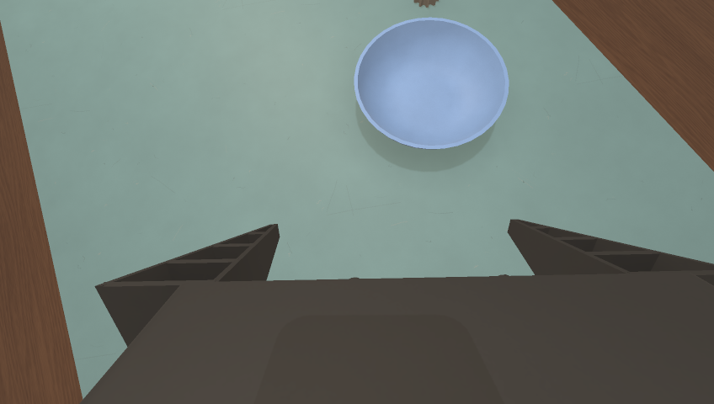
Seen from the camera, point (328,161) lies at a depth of 244 mm.
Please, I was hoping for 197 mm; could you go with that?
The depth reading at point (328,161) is 244 mm.
